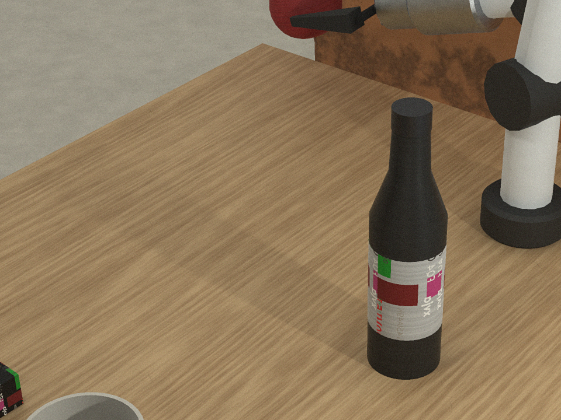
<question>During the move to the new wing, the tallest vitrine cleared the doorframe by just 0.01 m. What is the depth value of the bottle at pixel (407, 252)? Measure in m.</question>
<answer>0.941</answer>
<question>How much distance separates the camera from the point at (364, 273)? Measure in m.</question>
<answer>1.133</answer>
